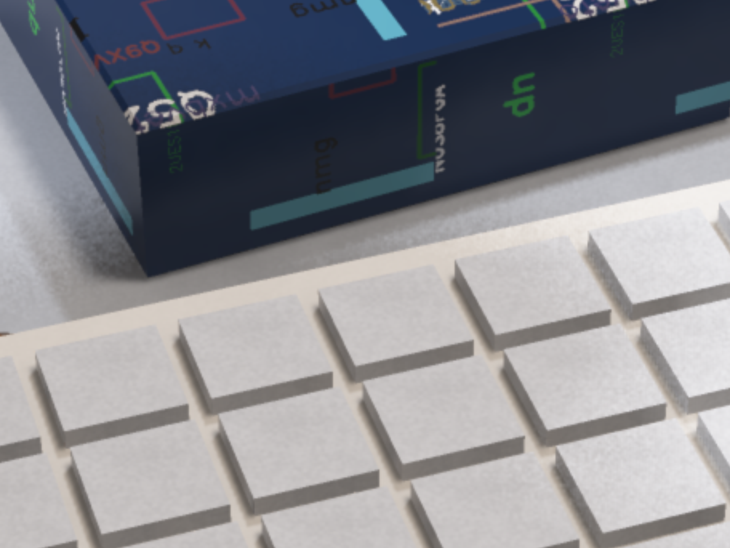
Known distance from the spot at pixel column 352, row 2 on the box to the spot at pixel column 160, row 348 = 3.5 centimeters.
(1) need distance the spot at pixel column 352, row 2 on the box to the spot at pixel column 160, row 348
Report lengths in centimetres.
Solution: 3.5 centimeters
